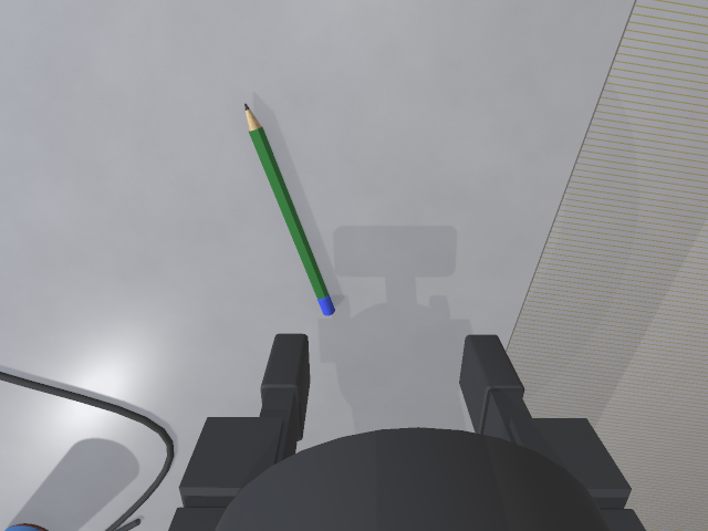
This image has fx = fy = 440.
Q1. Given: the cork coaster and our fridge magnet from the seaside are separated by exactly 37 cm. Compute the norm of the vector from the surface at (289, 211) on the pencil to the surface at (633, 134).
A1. Measured point to point, the surface at (289, 211) on the pencil and the surface at (633, 134) are 112.1 cm apart.

